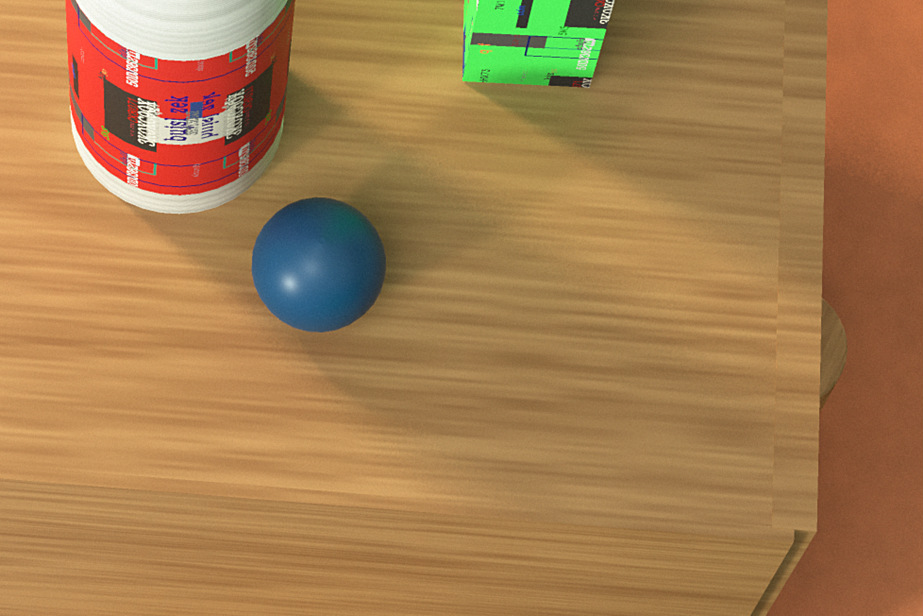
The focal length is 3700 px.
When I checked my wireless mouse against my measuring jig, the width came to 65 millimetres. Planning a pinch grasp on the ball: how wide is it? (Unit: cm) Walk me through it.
Depth: about 105.2 cm
Edges: (271, 312), (366, 217)
Span in pixels = sqrt((366 - 271)^2 + (312 - 217)^2) = 134 px
True span = depth * span in pixels / focal length = 105.2 * 134 / 3700 = 3.8 cm
